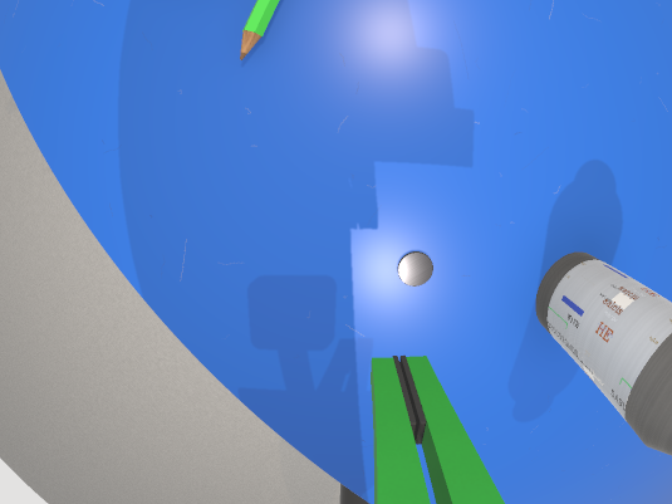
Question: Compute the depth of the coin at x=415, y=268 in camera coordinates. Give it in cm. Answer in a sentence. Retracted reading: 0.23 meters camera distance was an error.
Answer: Its depth is about 16.9 cm.

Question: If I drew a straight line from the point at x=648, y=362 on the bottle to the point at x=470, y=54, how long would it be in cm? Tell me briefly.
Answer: 15.6 cm or so.

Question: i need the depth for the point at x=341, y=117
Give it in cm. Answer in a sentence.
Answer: It's about 15 cm away.

